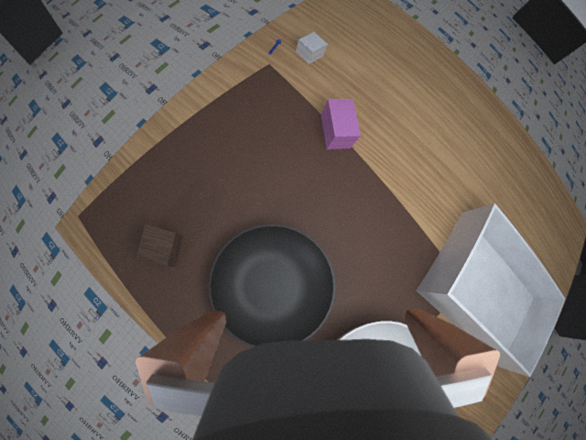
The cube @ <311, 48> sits 47 centimeters from the camera.
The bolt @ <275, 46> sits 49 centimeters from the camera.
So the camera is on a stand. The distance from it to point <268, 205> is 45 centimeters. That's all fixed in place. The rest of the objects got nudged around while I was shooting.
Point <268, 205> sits 45 centimeters from the camera.
